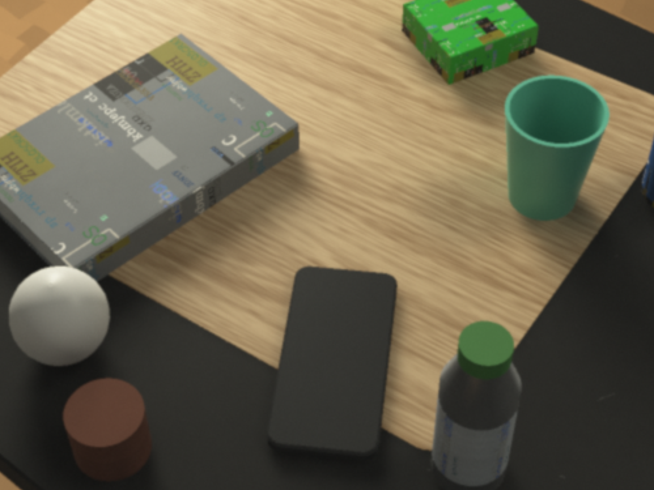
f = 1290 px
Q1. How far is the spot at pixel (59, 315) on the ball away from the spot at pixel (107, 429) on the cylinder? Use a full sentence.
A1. The spot at pixel (59, 315) on the ball and the spot at pixel (107, 429) on the cylinder are 8.3cm apart.

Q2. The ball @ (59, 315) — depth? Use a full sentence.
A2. The range from the camera to the ball @ (59, 315) is 80.3cm.

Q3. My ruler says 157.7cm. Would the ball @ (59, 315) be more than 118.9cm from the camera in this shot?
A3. yep

